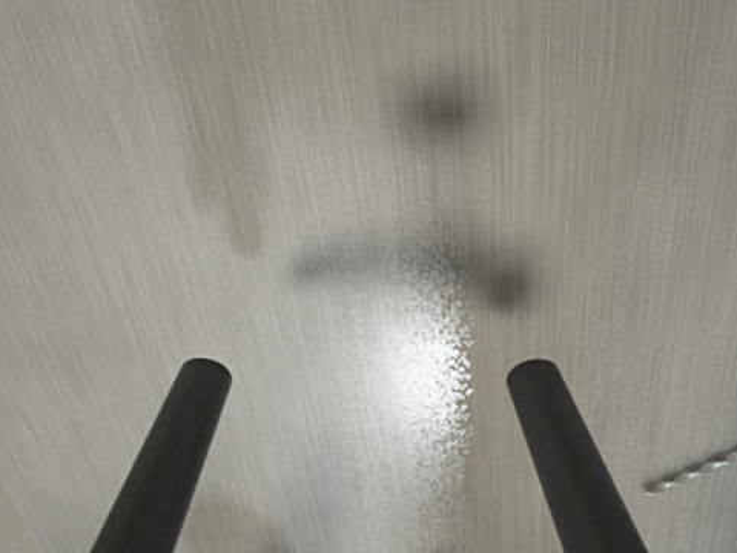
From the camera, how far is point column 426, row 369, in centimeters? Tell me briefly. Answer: The depth is 14.8 cm.
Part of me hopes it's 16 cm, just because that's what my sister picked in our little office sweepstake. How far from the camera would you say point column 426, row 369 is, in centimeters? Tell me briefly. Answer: That's 14.8 cm.
